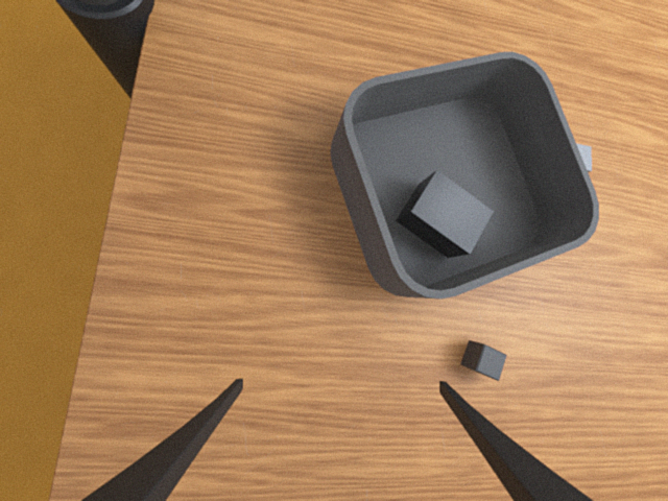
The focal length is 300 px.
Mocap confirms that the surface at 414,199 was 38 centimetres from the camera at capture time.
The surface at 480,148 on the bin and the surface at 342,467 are 46.2 centimetres apart.
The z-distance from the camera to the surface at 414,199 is 38 centimetres.
